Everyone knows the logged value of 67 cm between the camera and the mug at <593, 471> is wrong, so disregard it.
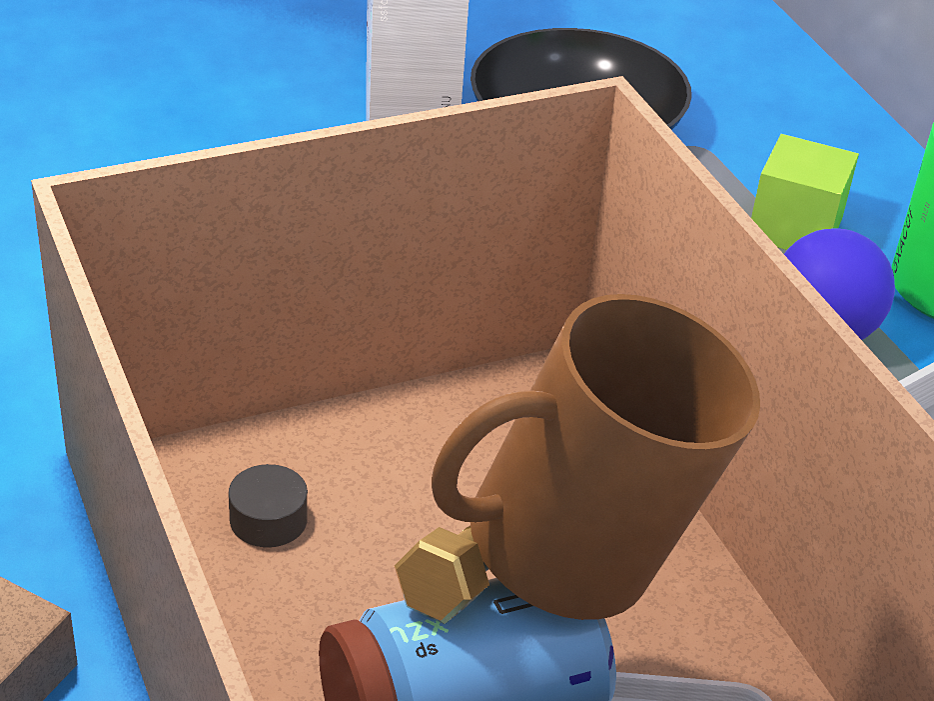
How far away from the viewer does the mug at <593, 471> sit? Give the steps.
Actual span ≈ 13.0 cm
Edge pixels: (501, 581), (682, 310)
Span in pixels = √((682 − 501)² + (581 − 310)²) = 326 px
Focal length ≈ 1680 px
Depth = focal length × actual span ÷ span in pixels = 1680 × 13.0 ÷ 326 = 67.0 cm
